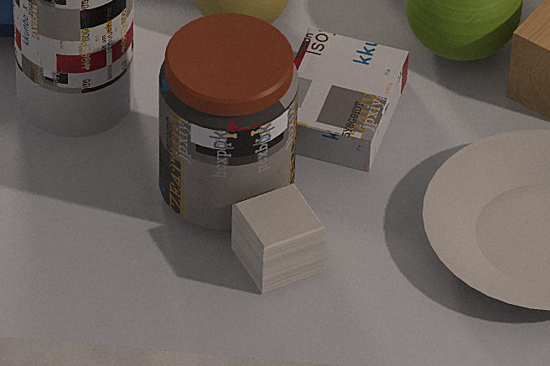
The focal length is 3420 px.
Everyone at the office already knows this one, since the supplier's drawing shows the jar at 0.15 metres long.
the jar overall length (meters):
0.15
